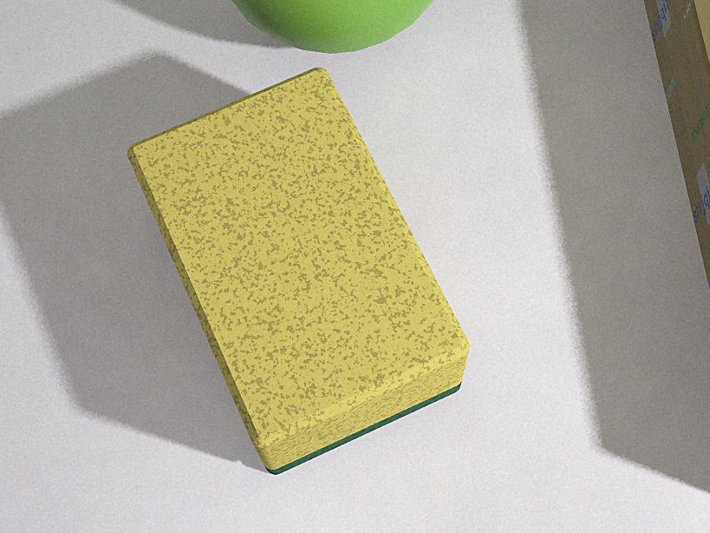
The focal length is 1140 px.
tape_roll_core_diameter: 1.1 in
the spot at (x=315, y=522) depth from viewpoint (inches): 11
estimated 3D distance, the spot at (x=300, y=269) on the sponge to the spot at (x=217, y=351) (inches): 1
